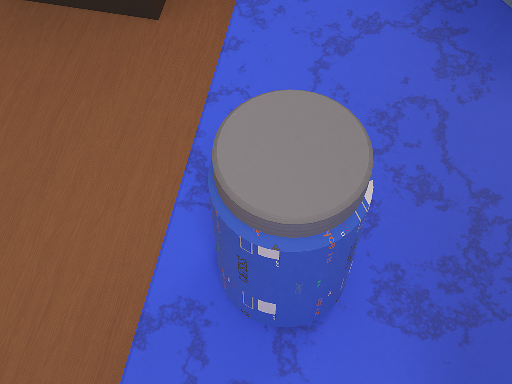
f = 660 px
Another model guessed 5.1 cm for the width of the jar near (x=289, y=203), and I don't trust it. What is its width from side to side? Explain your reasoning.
Distance ≈ 26.3 cm
Opposite edges: (211, 208), (368, 208)
Span in the image = 368 − 211 = 157 px
Actual span = distance × span in the image ÷ focal length = 26.3 × 157 ÷ 660 = 6.3 cm
